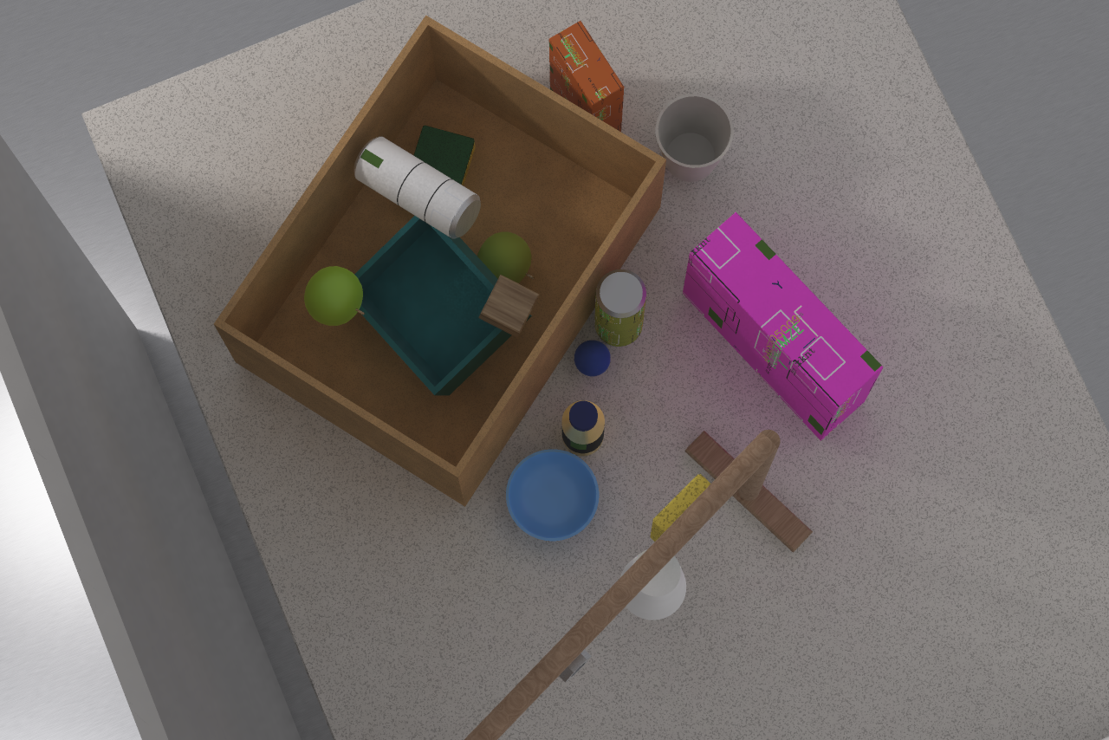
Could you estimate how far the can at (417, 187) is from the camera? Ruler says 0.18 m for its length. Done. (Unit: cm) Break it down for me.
Real span = 18.0 cm, as given
Edge pixels: (360, 151), (474, 222)
Span in the image = √((474 - 360)² + (222 - 151)²) = 134 px
Focal length ≈ 2430 px
Distance from the camera = focal length · real span / span in the image = 2430 · 18.0 / 134 = 326.4 cm
